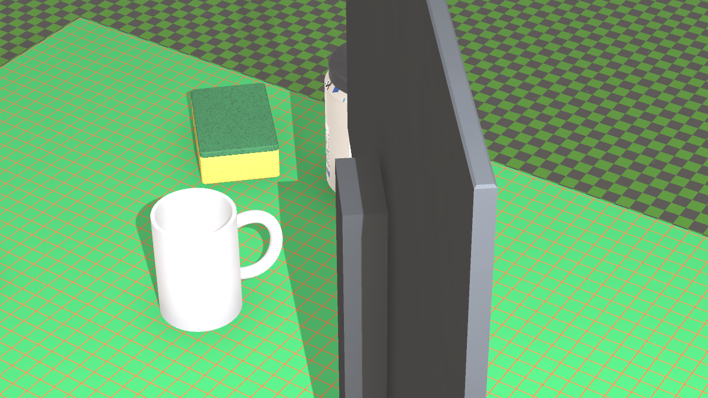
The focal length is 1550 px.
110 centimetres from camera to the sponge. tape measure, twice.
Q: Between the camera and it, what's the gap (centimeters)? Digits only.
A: 110
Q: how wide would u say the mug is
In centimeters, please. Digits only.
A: 8.3
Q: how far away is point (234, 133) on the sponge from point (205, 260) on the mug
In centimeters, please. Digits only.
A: 18.2
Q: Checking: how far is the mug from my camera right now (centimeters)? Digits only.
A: 93.8
